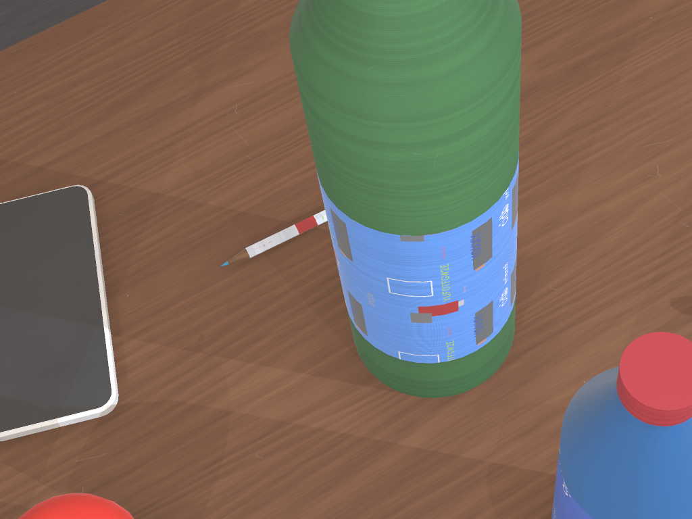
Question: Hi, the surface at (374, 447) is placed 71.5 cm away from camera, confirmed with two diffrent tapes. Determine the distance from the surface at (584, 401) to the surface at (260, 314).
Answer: About 29.6 cm

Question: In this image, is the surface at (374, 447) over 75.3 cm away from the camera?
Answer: No

